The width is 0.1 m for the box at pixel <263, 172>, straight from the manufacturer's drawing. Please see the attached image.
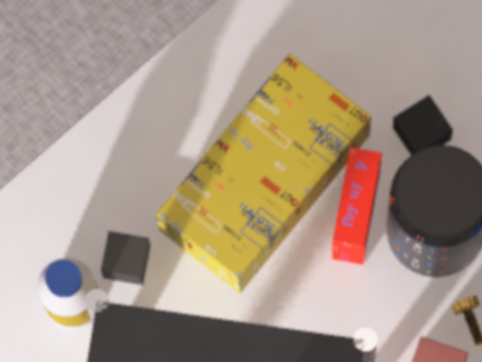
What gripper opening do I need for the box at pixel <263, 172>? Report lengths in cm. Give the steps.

Physical size ≈ 10.0 cm (from the question)
No estimate is needed, so the answer is 10.0 cm.
